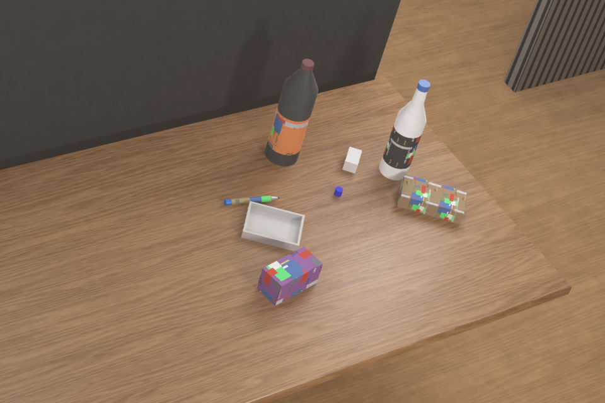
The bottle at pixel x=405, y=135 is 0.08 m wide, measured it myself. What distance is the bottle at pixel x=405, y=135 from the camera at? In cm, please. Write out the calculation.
True size = 8.0 cm (given)
Endpoints: (394, 124), (421, 134)
Apparent size = √((421 − 394)² + (134 − 124)²) = 29 px
Focal length ≈ 1570 px
Distance = focal length × true size / apparent size = 1570 × 8.0 / 29 = 433.1 cm
